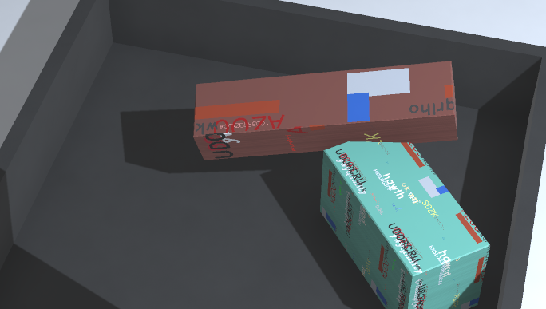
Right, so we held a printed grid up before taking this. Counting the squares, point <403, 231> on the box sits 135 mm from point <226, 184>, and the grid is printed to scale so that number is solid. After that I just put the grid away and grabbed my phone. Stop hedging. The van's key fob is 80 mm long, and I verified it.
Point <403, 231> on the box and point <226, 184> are 135 mm apart.
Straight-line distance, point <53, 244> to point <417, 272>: 214 mm.
